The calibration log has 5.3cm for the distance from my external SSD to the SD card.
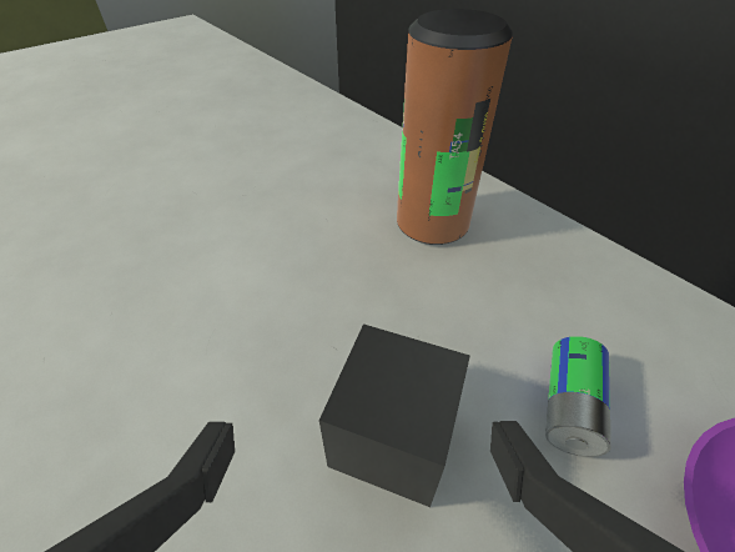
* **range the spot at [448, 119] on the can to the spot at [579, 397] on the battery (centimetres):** 15.2
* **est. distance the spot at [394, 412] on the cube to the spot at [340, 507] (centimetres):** 5.7
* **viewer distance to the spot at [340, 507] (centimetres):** 18.2
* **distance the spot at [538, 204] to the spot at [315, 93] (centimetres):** 28.3
